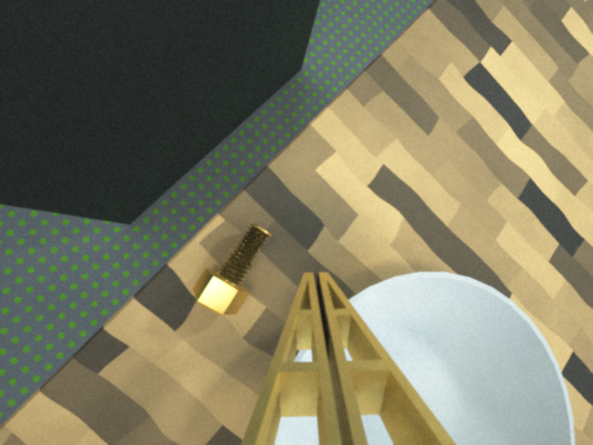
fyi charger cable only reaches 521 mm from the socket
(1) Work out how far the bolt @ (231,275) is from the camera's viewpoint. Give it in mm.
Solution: 128 mm
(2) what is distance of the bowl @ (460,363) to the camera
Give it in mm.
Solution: 163 mm
